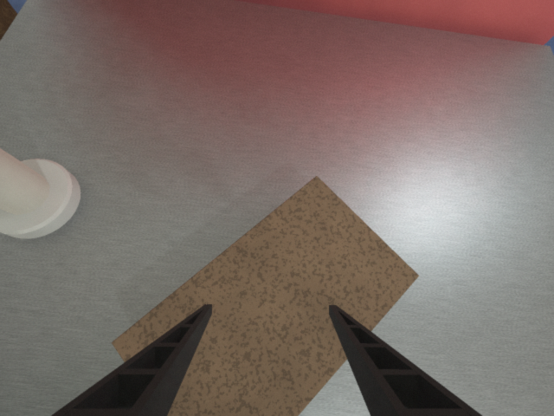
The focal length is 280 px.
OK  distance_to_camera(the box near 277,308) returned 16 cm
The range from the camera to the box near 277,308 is 16 cm.
